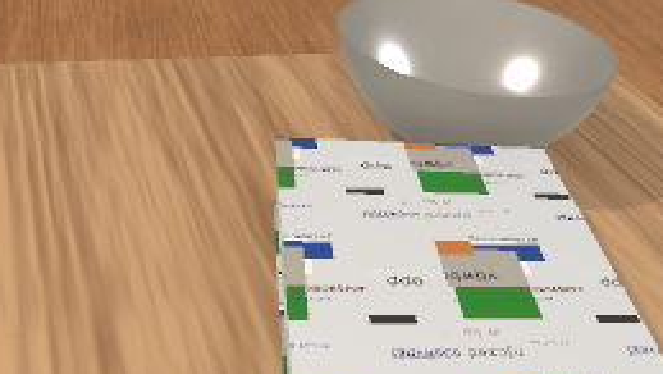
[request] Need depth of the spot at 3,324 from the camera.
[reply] 29.3 cm
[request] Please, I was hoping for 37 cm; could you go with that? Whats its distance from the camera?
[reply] 29.3 cm
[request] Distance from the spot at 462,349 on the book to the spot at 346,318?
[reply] 3.8 cm
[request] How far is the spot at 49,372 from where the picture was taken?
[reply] 27.4 cm
